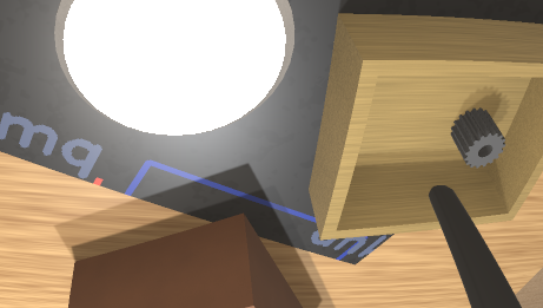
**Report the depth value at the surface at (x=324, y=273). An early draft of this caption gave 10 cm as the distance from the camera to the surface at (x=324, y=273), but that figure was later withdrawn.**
The surface at (x=324, y=273) sits about 34.6 cm away.

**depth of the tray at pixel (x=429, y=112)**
24.2 cm or so.

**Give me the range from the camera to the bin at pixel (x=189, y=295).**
25.5 cm.

